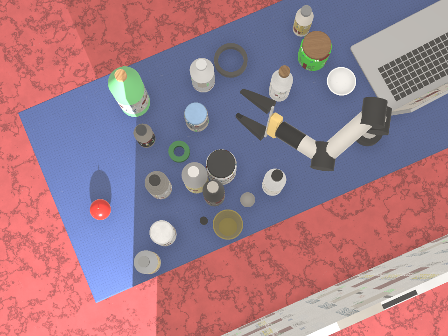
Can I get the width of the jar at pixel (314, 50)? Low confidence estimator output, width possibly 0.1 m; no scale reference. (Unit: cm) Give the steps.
Distance ≈ 215.8 cm
Edge pixels: (300, 46), (329, 55)
Span in pixels = sqrt((329 - 300)^2 + (55 - 46)^2) = 30 px
Focal length ≈ 770 px
Actual span = distance * span in pixels / focal length = 215.8 * 30 / 770 = 8.4 cm
